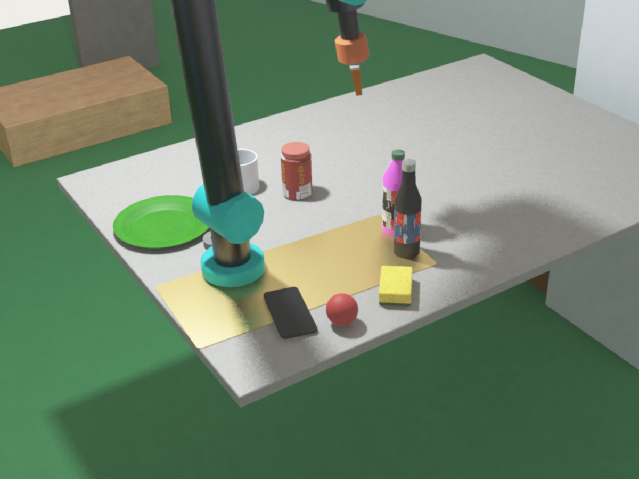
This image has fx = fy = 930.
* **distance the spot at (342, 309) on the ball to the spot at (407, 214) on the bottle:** 30 cm
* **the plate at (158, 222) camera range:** 225 cm
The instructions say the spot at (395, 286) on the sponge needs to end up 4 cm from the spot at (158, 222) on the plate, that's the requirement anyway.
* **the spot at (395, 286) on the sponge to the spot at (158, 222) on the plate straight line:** 64 cm
